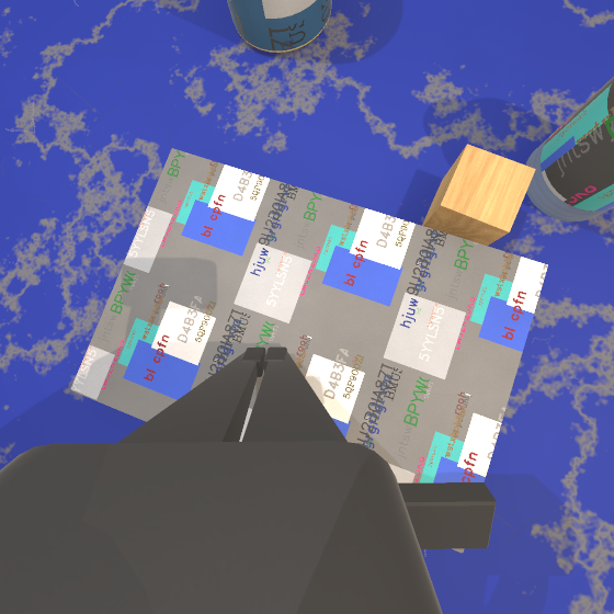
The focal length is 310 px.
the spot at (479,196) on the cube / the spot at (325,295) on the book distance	8.9 cm
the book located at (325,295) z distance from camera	16.5 cm
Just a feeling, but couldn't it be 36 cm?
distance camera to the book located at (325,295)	16.5 cm
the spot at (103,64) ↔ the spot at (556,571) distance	40.8 cm
